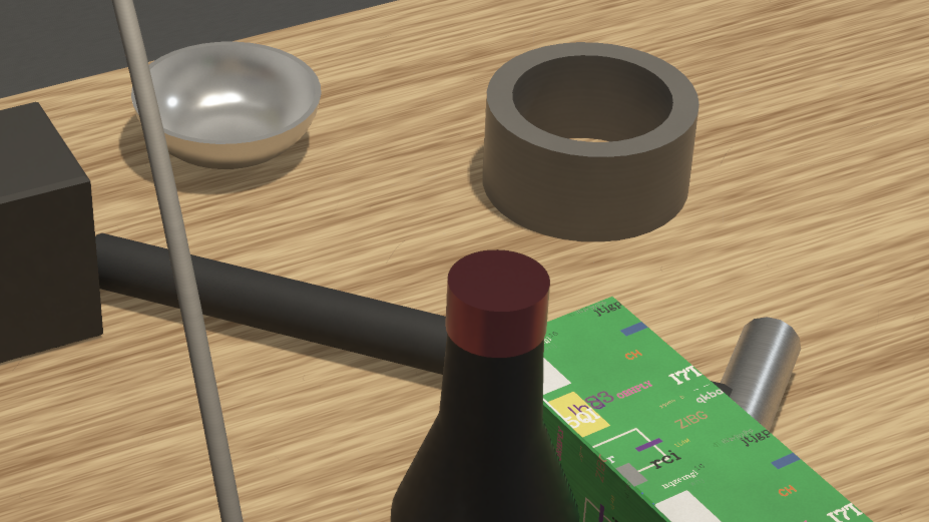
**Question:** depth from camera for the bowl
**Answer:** Roughly 1146 millimeters.

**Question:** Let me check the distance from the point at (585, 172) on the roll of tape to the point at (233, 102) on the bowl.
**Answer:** Roughly 203 millimeters.

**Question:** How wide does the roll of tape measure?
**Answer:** Roughly 97 millimeters.

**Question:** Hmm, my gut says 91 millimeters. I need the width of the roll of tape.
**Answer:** Roughly 97 millimeters.

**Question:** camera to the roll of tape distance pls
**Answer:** Roughly 1040 millimeters.

